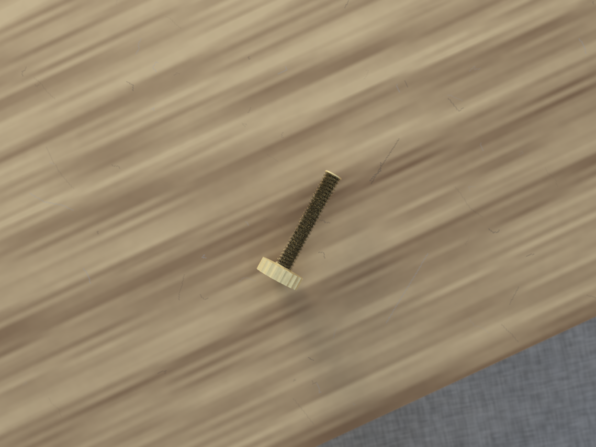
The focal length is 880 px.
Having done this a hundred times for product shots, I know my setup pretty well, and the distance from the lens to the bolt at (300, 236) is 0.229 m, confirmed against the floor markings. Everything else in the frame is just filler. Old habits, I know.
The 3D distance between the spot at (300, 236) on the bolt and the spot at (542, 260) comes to 0.066 m.
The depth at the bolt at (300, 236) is 0.229 m.
